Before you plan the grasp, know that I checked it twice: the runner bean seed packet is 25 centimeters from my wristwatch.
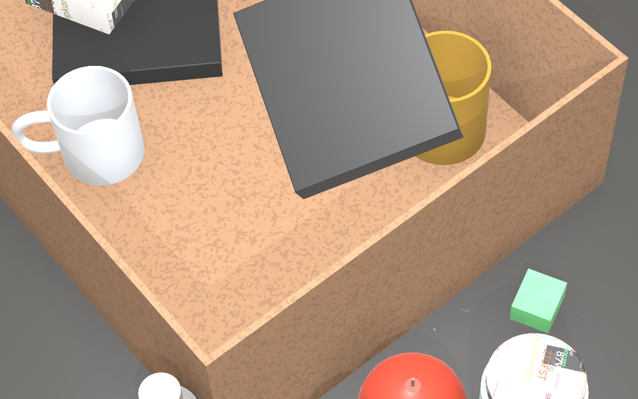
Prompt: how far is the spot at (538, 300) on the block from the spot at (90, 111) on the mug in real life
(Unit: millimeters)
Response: About 424 mm

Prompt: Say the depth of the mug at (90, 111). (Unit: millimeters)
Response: About 1326 mm

